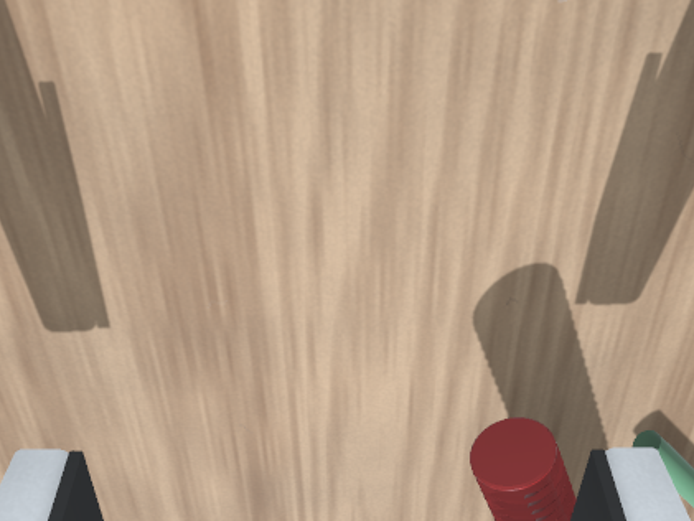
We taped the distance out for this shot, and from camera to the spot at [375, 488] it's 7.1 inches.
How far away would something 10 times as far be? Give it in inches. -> That would be 71 inches.
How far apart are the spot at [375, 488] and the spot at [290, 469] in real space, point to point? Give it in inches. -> It comes to 0.8 inches.
